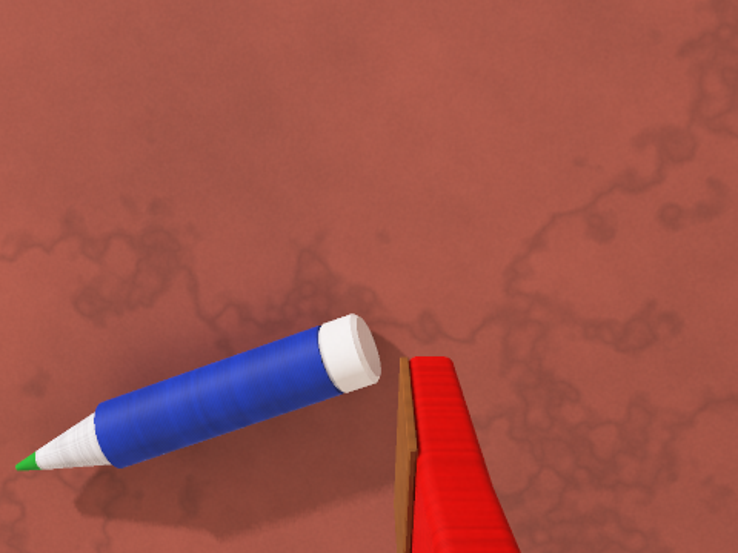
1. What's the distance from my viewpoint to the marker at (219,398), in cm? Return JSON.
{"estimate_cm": 23}
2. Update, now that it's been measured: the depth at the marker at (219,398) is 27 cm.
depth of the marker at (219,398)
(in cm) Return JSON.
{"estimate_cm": 27}
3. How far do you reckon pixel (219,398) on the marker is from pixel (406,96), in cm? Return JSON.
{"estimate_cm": 9}
